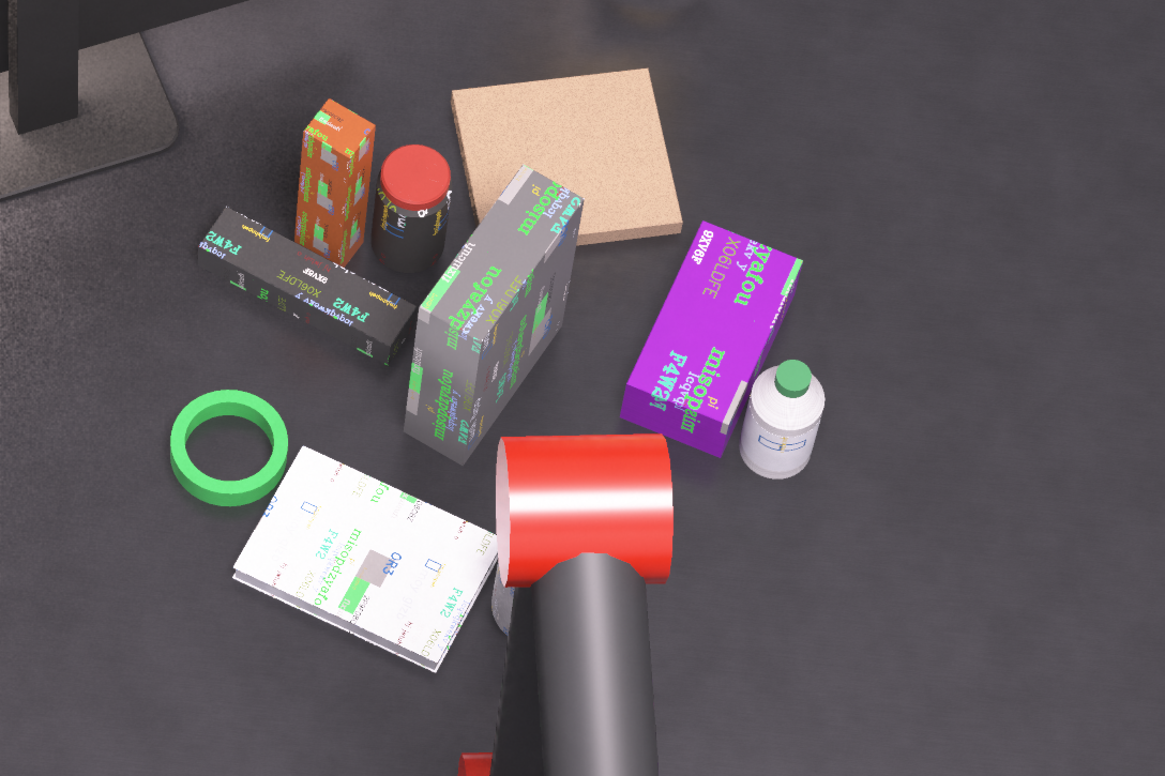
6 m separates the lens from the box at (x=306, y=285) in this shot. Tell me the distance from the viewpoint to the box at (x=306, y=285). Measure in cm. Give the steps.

Depth = 600.0 cm (from the question)
Answer: 600.0 cm
